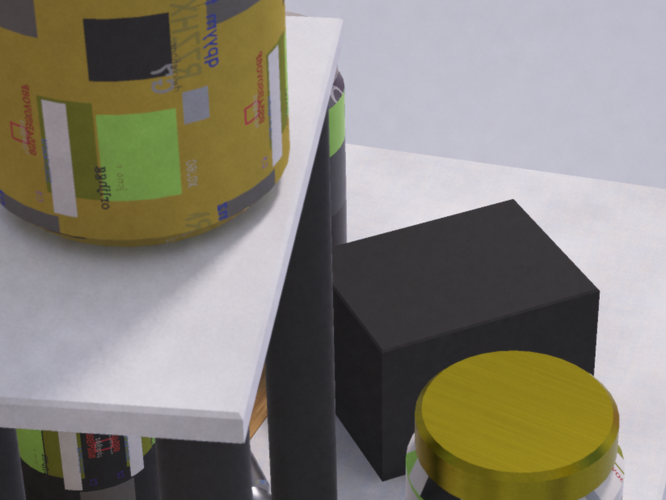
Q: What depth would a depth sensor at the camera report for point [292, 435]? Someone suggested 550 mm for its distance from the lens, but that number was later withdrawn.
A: 582 mm.
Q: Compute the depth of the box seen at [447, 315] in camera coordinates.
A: 759 mm.
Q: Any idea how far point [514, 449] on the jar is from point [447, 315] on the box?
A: 180 mm.
